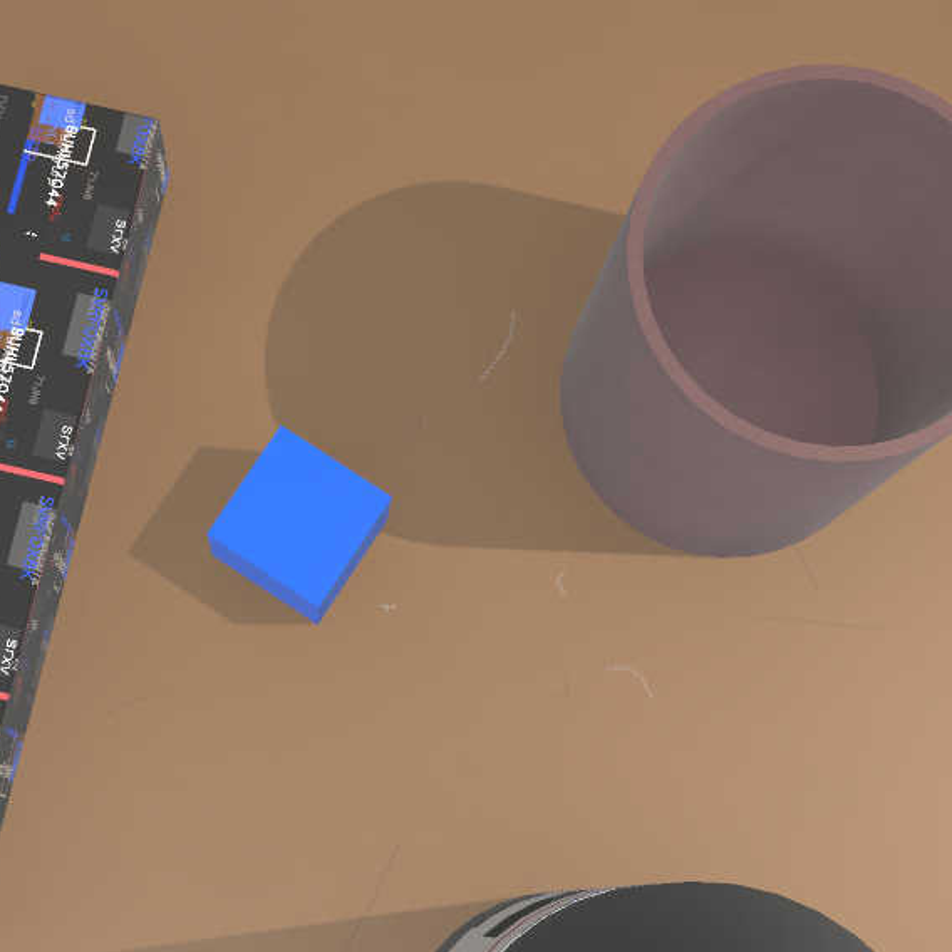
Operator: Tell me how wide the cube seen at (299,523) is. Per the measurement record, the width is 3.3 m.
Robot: Roughly 3.3 cm. The 3.3 m figure must have the wrong number or unit.
